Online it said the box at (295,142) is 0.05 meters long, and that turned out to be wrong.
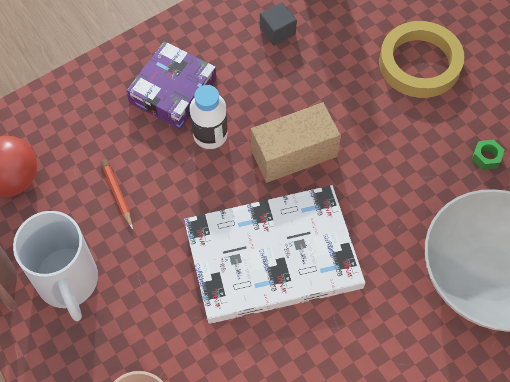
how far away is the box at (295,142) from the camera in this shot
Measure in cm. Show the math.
Real span ~ 10.7 cm
Edges: (254, 157), (336, 127)
Span in pixels = sqrt((336 - 254)**2 + (157 - 127)**2) = 87 px
Focal length ~ 890 px
Distance from the camera = focal length * real span / span in pixels = 890 * 10.7 / 87 = 109.5 cm
